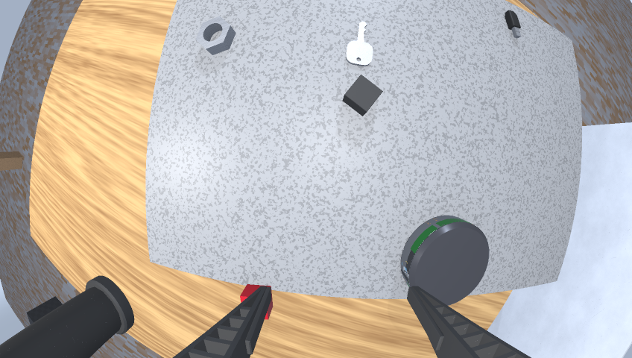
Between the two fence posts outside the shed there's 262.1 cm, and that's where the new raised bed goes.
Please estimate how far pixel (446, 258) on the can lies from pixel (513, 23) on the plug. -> 27.5 cm
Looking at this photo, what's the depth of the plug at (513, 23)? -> 18.2 cm
